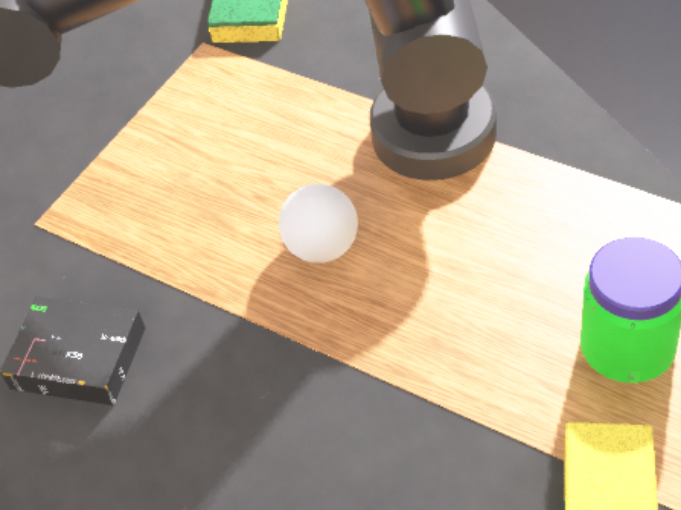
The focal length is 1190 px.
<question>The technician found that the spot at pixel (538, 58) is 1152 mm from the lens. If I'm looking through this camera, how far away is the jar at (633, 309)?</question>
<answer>Around 843 mm</answer>
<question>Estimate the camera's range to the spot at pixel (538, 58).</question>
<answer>1152 mm</answer>
